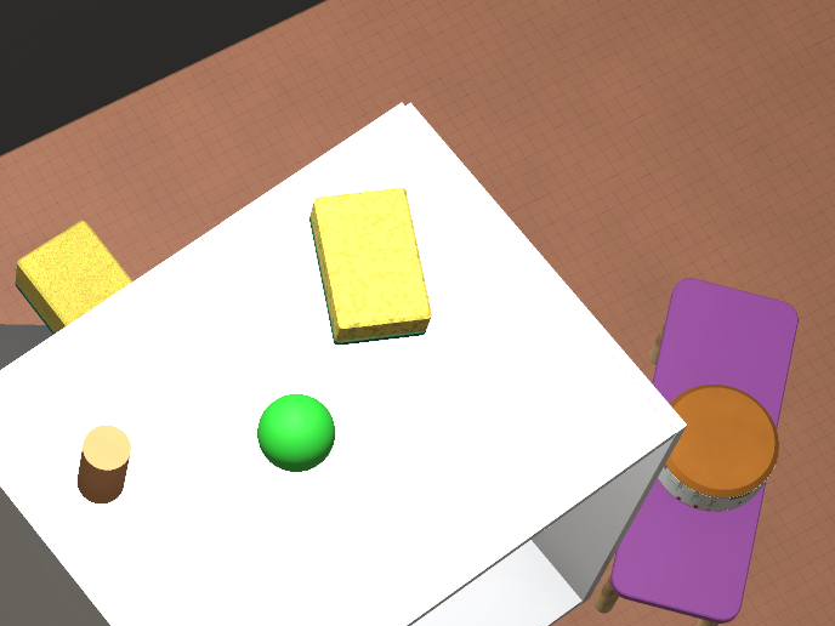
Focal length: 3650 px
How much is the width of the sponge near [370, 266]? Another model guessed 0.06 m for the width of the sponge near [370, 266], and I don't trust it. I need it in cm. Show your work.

Depth: about 230.2 cm
Endpoints: (320, 276), (419, 256)
Span in pixels = sqrt((419 - 320)^2 + (276 - 256)^2) = 101 px
Real span = depth * span in pixels / focal length = 230.2 * 101 / 3650 = 6.4 cm
